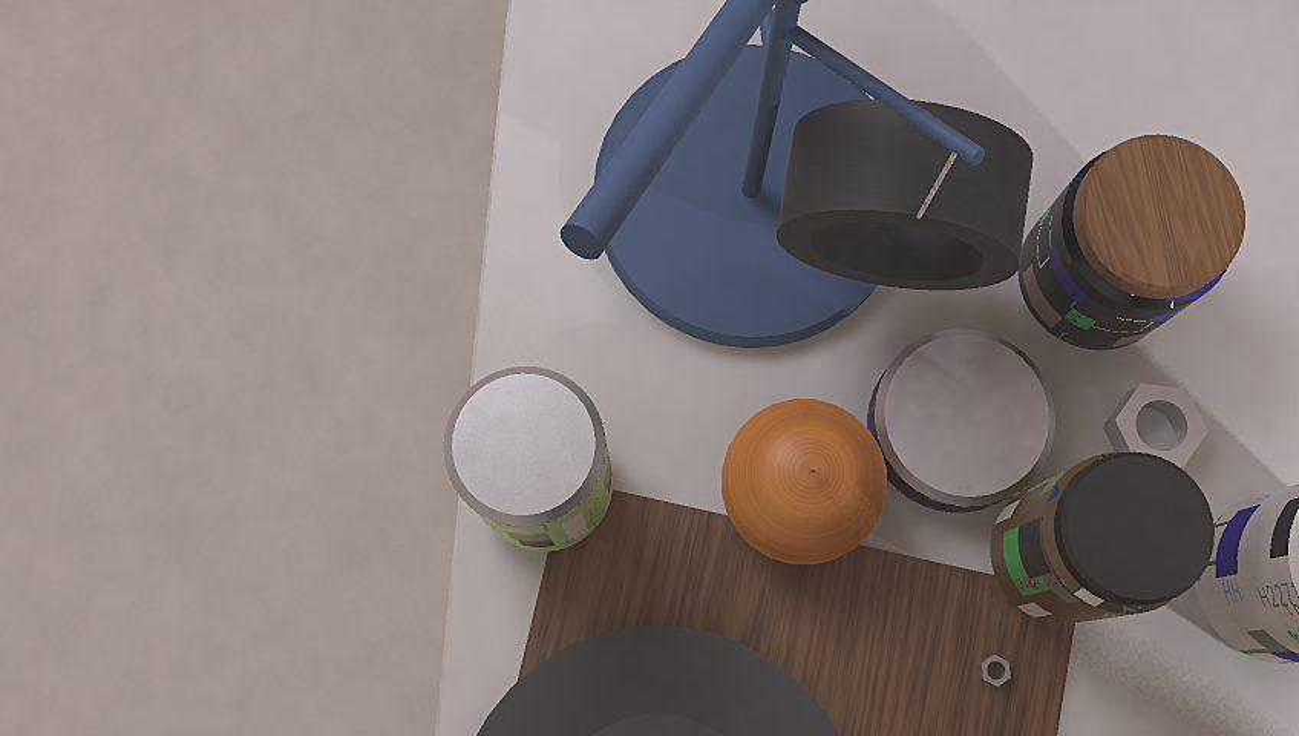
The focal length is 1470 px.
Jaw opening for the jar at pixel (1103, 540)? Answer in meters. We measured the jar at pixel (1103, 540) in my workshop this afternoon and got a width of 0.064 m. 0.064
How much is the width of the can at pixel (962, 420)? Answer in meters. 0.084
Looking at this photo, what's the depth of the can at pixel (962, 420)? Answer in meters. 0.689
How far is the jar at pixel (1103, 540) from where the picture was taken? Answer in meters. 0.586
